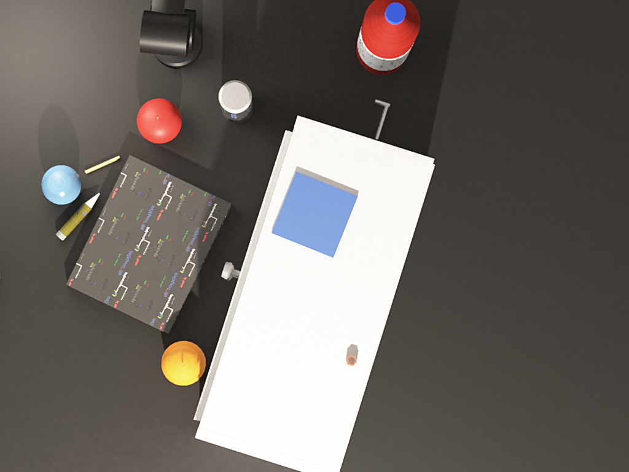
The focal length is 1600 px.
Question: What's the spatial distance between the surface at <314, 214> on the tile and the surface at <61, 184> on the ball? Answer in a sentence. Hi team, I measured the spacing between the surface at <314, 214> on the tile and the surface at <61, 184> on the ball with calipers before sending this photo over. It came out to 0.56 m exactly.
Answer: The surface at <314, 214> on the tile and the surface at <61, 184> on the ball are 0.56 m apart.

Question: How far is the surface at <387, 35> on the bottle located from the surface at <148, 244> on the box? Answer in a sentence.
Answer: The segment joining the surface at <387, 35> on the bottle and the surface at <148, 244> on the box has a length of 0.69 m.

